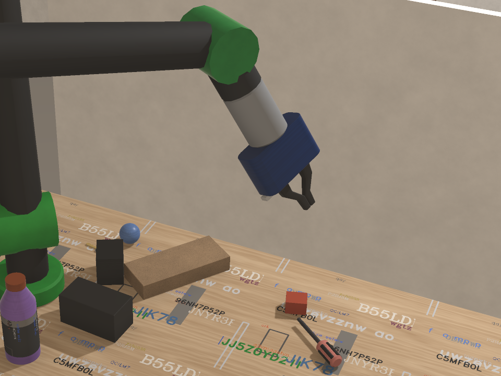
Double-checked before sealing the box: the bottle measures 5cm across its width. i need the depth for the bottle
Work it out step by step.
Actual size = 5.0 cm, as given
Edge pixels: (1, 320), (37, 316)
Size in pixels = √((37 − 1)² + (320 − 316)²) = 36 px
Focal length ≈ 970 px
Distance = focal length × actual size ÷ size in pixels = 970 × 5.0 ÷ 36 = 134.7 cm
